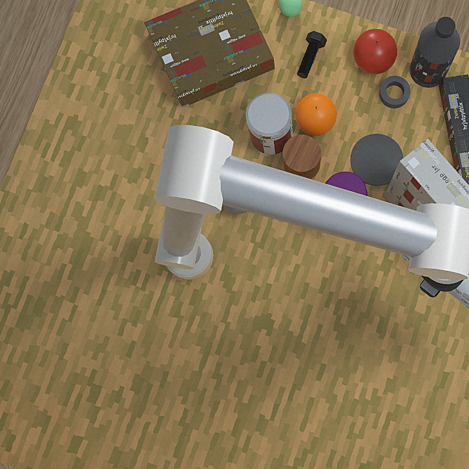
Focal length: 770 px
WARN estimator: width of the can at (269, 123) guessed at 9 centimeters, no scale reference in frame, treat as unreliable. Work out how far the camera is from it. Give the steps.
Real span: about 7.1 cm
Endpoints: (247, 124), (291, 122)
Apparent span = sqrt((291 - 247)^2 + (124 - 122)^2) = 44 px
Distance = focal length * real span / apparent span = 770 * 7.1 / 44 = 124.2 cm
